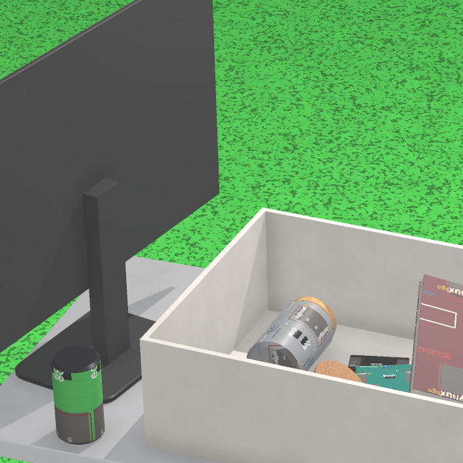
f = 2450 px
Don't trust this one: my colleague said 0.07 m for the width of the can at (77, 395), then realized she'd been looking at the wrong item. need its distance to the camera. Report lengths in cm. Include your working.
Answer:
Real size ≈ 6.4 cm
Endpoints: (54, 396), (101, 393)
Apparent size = sqrt((101 - 54)^2 + (396 - 393)^2) = 47 px
Depth = focal length * real size / apparent size = 2450 * 6.4 / 47 = 333.6 cm
